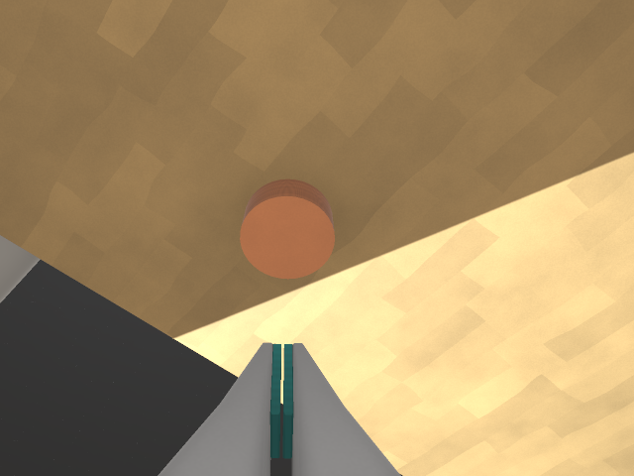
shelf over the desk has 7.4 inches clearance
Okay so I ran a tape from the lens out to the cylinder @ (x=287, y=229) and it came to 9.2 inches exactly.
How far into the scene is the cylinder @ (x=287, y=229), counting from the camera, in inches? 9.2
